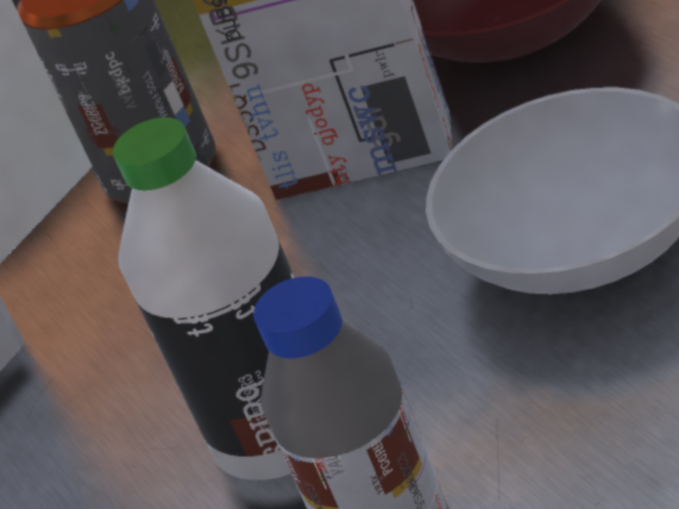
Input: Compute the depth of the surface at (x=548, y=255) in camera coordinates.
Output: 86.9 cm
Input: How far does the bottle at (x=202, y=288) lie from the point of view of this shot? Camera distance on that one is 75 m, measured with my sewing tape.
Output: 75 m can't be right. It looks like about 75.1 cm.
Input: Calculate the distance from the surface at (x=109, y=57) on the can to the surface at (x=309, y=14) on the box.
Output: 11.1 cm
